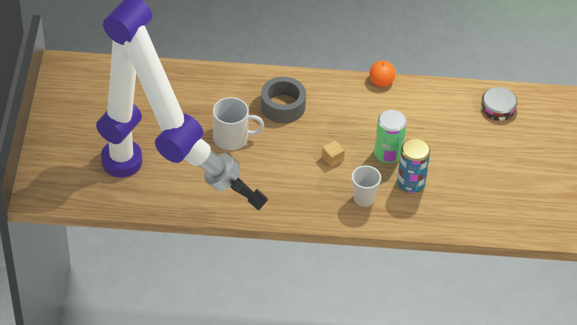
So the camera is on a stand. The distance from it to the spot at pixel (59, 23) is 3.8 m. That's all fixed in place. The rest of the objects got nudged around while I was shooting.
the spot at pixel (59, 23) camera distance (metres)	3.8
